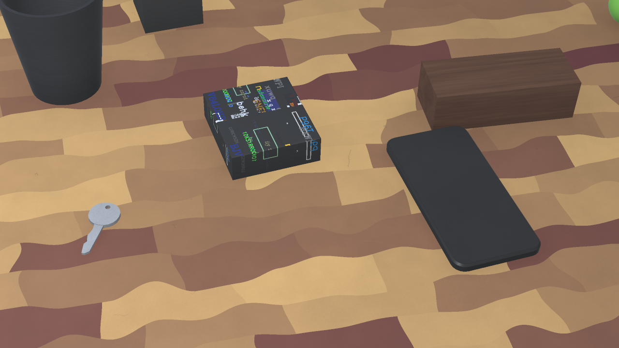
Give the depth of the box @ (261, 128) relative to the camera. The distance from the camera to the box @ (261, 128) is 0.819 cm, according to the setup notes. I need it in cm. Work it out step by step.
0.819 cm can't be right, so I'll go by the picture.
Actual span ≈ 7.8 cm
Endpoints: (214, 137), (308, 116)
Apparent span = sqrt((308 - 214)^2 + (137 - 116)^2) = 96 px
Focal length ≈ 1010 px
Distance = focal length * actual span / apparent span = 1010 * 7.8 / 96 = 82.1 cm
